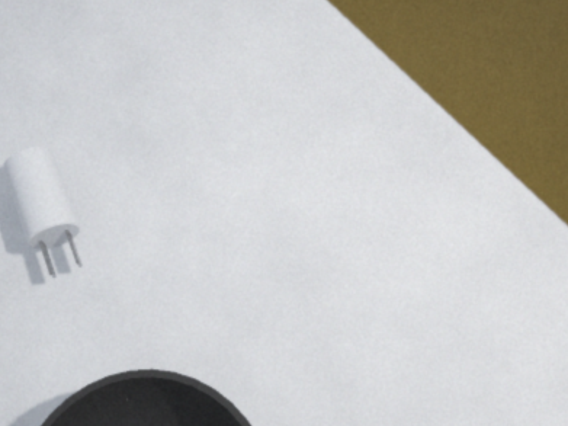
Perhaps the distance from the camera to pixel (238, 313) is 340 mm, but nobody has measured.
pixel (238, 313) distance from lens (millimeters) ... 270
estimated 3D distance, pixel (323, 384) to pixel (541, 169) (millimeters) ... 914
